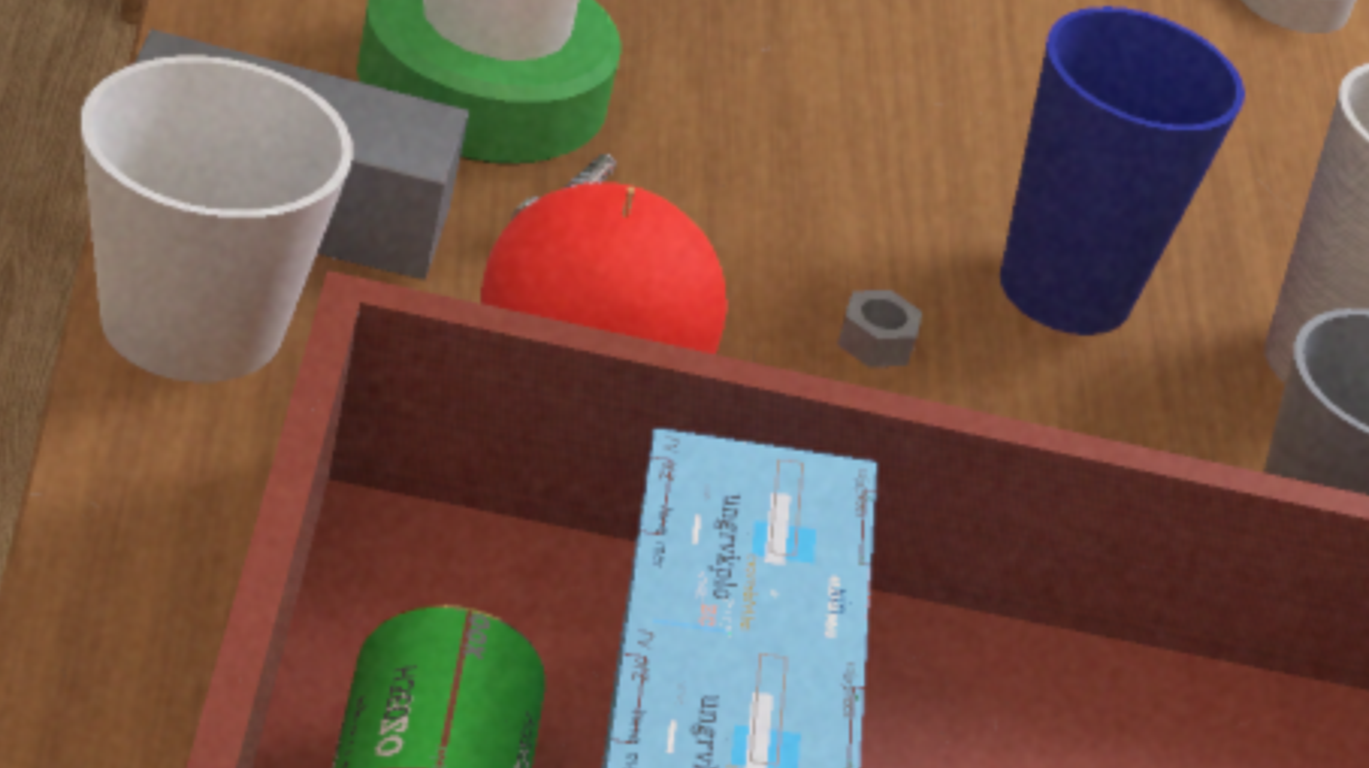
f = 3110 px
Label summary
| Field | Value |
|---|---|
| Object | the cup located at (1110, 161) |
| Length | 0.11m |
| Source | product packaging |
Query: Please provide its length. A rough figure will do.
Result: 0.11m
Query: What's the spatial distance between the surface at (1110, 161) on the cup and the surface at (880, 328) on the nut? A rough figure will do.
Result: about 0.1m
